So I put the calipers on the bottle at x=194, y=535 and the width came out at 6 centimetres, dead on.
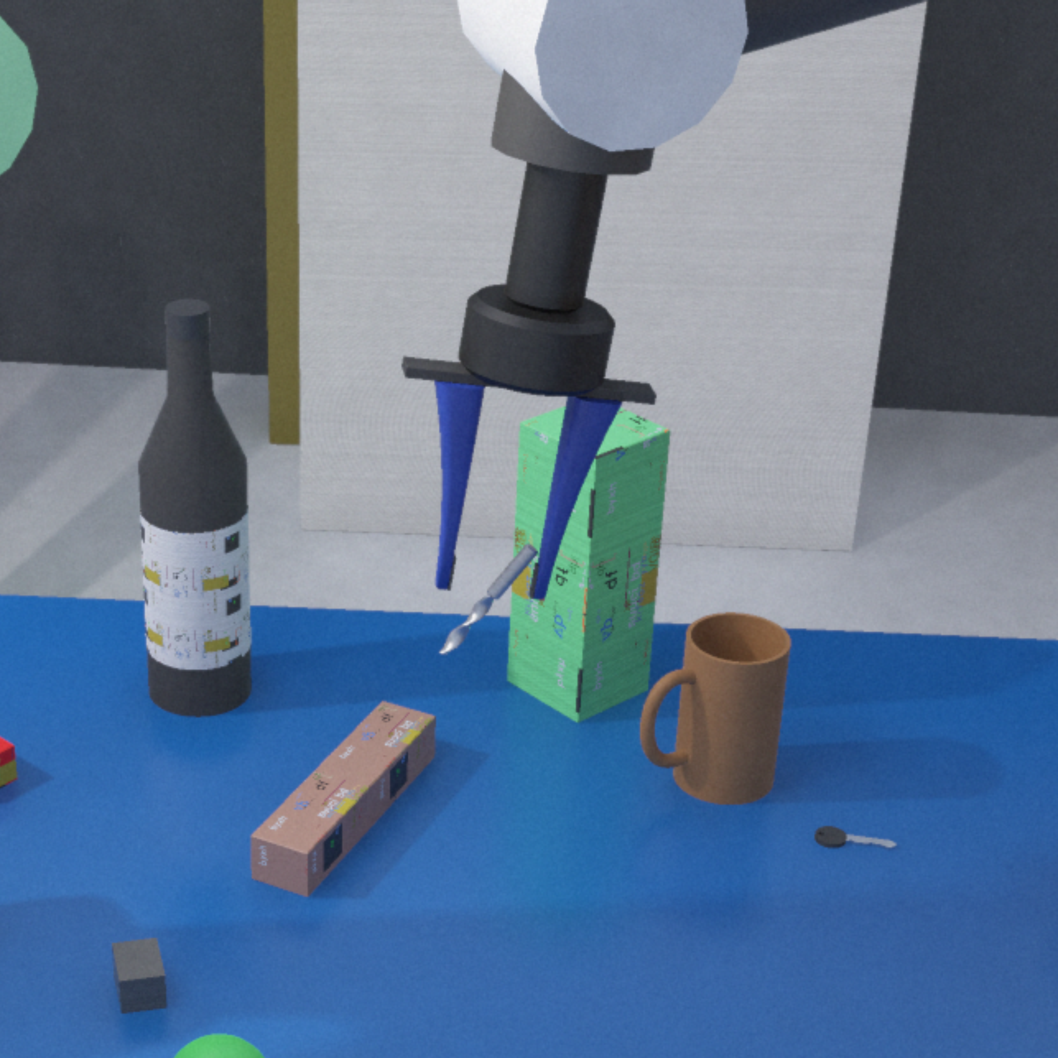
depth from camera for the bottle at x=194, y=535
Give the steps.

Real span = 6.0 cm (from the question)
Edges: (140, 510), (247, 506)
Apparent span = √((247 − 140)² + (510 − 506)²) = 107 px
Focal length ≈ 2260 px
Depth = focal length × real span ÷ apparent span = 2260 × 6.0 ÷ 107 = 126.7 cm
